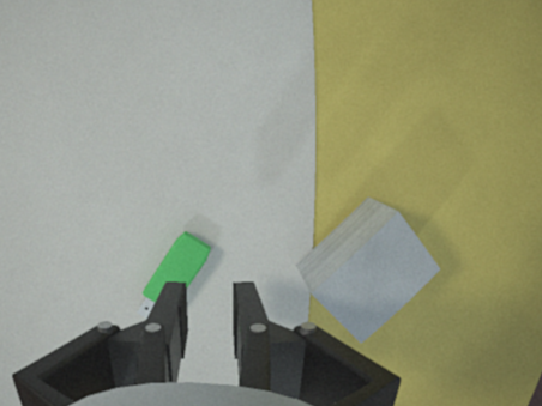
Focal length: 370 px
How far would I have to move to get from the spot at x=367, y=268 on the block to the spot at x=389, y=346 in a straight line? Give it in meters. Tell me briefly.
approx 0.088 metres

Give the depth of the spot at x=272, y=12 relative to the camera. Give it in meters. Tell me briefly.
The depth is 0.164 metres.

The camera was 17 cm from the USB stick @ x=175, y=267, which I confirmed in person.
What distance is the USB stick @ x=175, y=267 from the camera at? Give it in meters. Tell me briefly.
The depth is 0.17 metres.

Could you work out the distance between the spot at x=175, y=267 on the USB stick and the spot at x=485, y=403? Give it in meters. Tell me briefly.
I get 0.27 metres.

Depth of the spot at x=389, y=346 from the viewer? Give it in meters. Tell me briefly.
That's 0.207 metres.

